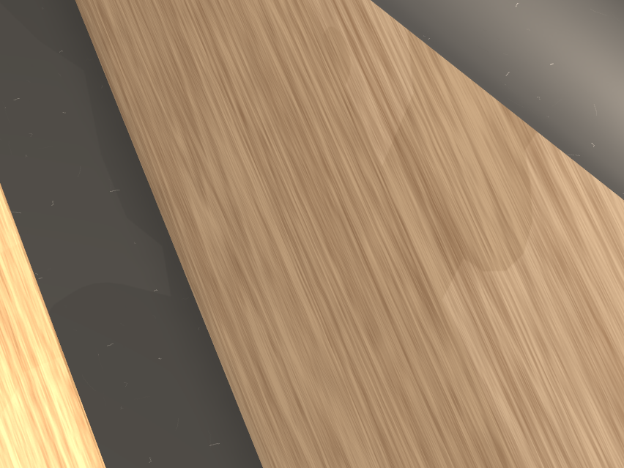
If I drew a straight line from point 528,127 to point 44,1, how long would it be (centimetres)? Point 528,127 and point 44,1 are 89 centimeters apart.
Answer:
89
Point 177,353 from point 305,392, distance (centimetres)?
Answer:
21
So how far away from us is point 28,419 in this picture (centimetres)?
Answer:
130
